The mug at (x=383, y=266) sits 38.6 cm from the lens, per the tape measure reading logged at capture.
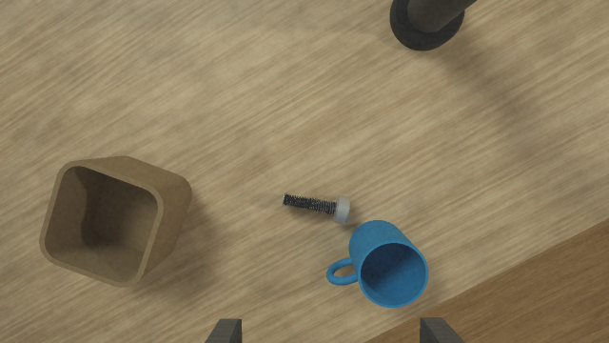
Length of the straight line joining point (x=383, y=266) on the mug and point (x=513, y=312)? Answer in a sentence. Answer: Going straight from point (x=383, y=266) on the mug to point (x=513, y=312) covers 121.3 cm.
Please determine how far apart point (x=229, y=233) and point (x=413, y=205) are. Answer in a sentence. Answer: The Euclidean distance from point (x=229, y=233) to point (x=413, y=205) measures 22.7 cm.
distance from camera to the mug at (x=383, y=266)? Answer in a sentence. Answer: The depth of the mug at (x=383, y=266) is 38.6 cm.
